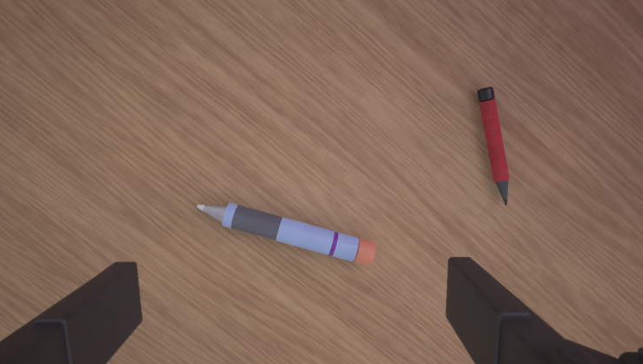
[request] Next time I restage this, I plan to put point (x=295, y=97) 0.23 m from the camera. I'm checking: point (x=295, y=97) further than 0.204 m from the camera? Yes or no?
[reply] Yes
